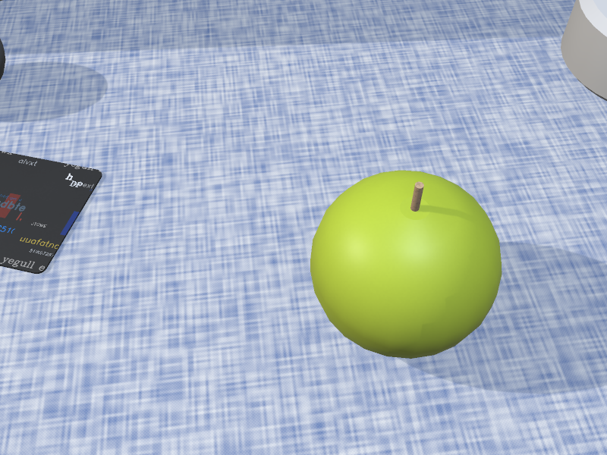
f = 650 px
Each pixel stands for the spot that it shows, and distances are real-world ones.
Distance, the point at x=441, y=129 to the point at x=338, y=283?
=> 126 mm
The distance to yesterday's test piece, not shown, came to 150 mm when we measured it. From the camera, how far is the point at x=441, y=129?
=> 288 mm
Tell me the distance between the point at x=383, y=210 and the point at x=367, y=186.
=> 13 mm
